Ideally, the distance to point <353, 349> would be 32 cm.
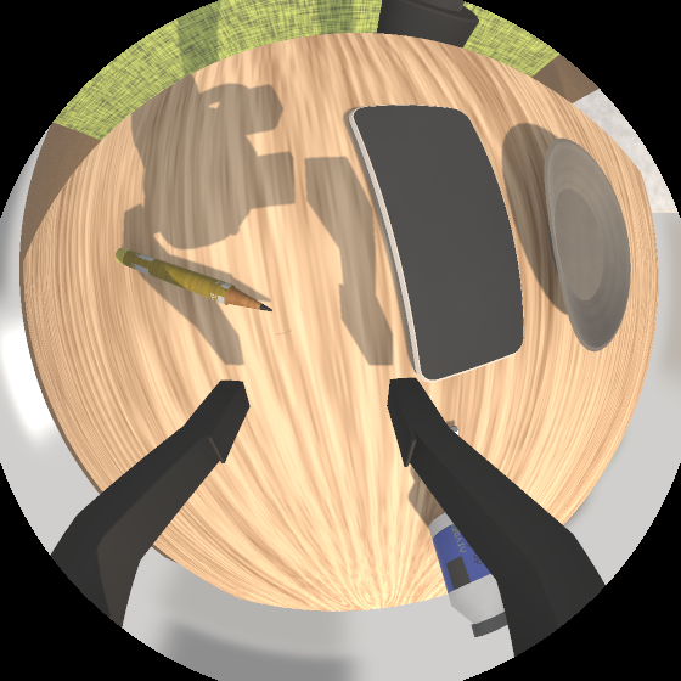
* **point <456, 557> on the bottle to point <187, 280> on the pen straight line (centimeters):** 25.3
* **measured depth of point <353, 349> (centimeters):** 10.3
